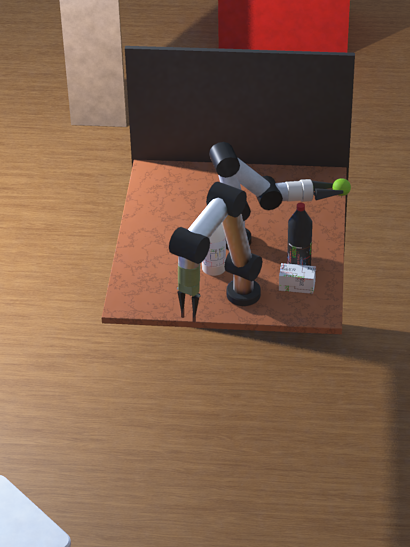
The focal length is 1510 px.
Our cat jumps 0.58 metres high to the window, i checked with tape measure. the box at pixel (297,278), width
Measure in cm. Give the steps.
Depth ≈ 542.0 cm
Edge pixels: (279, 276), (315, 280)
Size in pixels = √((315 − 279)² + (280 − 276)²) = 36 px
Real size = depth × size in pixels ÷ focal length = 542.0 × 36 ÷ 1510 = 12.9 cm
